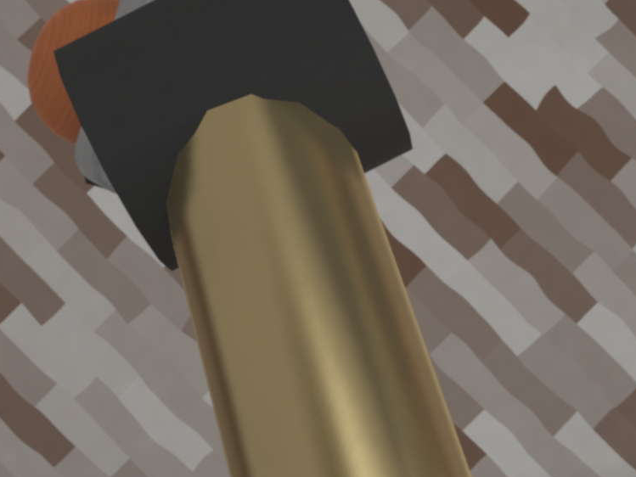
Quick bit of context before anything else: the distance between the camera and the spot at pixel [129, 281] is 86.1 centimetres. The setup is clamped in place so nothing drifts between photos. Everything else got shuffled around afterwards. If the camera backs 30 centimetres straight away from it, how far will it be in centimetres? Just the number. 116.1
